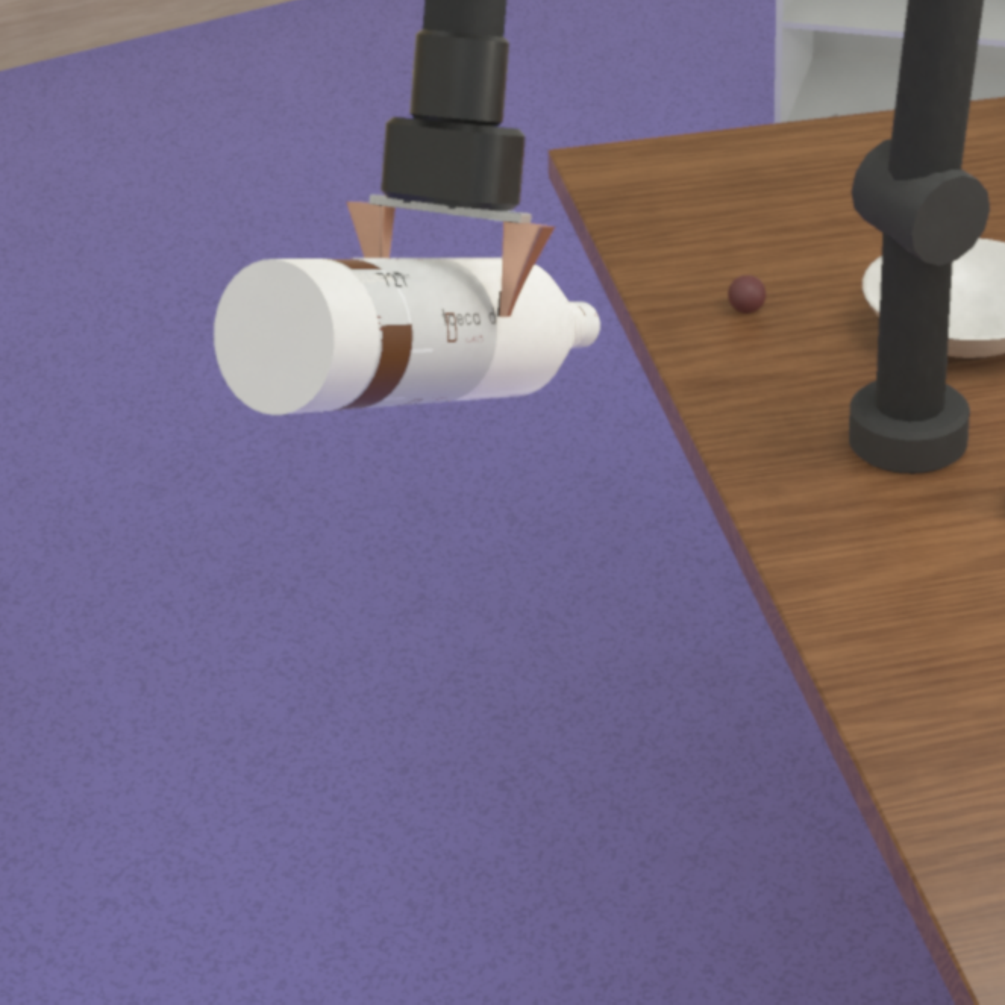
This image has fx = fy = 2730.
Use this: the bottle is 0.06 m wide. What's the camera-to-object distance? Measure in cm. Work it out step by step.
Real size = 6.0 cm (your figure)
Edge pixels: (407, 259), (407, 403)
Apparent size = 403 - 259 = 144 px
Depth = focal length * real size / apparent size = 2730 * 6.0 / 144 = 113.8 cm
